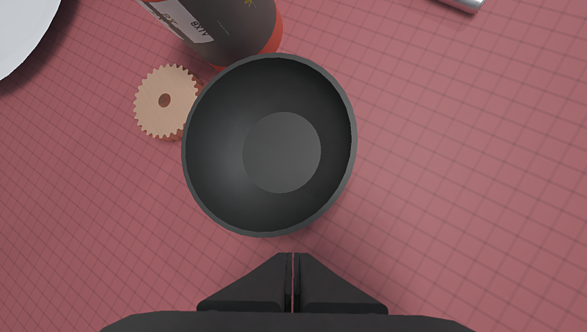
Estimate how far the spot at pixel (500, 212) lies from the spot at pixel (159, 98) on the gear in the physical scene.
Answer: 23.3 cm
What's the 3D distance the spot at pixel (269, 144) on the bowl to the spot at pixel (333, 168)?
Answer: 4.9 cm
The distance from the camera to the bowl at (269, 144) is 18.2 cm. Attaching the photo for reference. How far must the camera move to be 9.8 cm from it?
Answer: 8.4 cm
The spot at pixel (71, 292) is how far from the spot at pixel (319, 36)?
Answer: 28 cm
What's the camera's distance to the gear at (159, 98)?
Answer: 20 cm
